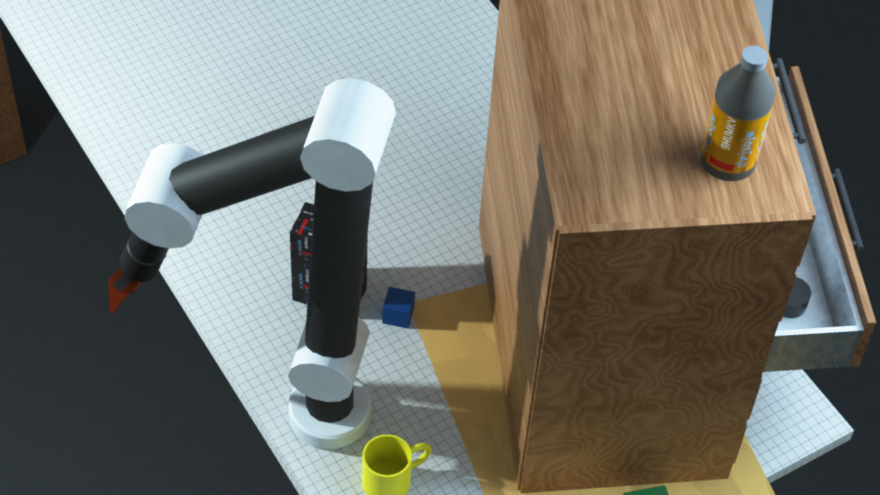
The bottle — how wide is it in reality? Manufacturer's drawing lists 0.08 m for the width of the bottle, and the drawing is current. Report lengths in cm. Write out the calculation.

Real size ≈ 8.0 cm (your figure)
There's nothing to calculate: the width is 8.0 cm.
